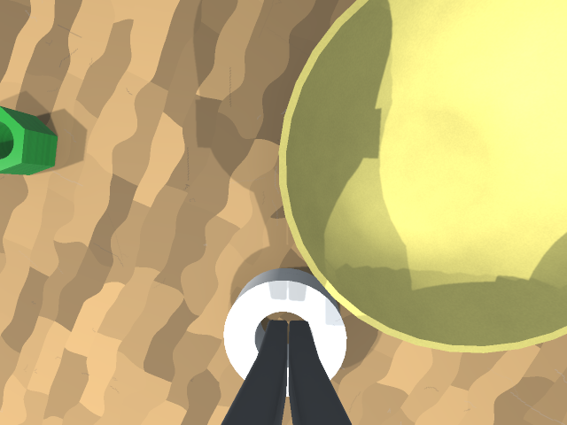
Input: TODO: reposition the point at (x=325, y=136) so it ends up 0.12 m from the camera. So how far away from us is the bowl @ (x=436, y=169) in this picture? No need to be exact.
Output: Around 0.12 m.
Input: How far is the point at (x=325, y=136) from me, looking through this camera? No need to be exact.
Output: Around 0.11 m.
